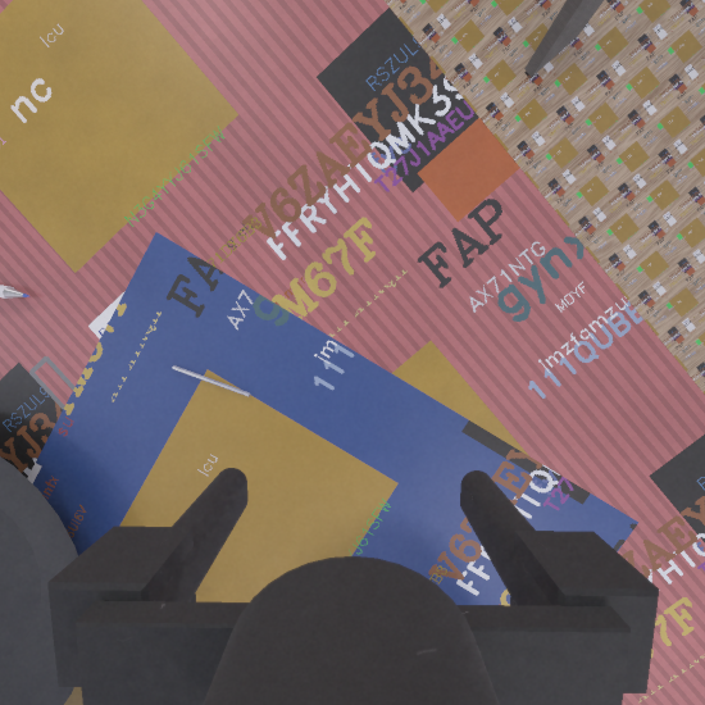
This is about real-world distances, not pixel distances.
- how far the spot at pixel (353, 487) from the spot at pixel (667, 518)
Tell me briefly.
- Straight line: 8.9in.
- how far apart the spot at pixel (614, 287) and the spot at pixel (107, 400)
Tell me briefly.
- Around 14.4in.
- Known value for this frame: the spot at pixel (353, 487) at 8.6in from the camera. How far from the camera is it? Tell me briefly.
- 8.6in from the camera.
